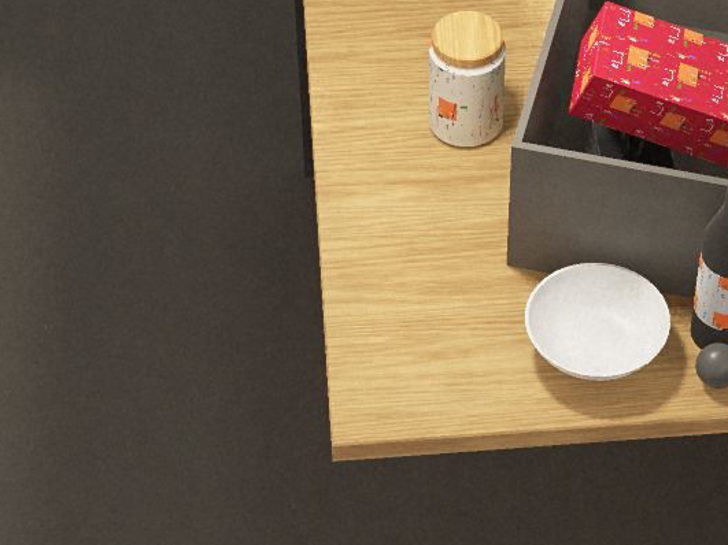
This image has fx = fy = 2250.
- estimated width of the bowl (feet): 0.4
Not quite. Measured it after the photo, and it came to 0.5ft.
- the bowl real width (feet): 0.5
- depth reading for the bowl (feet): 7.9
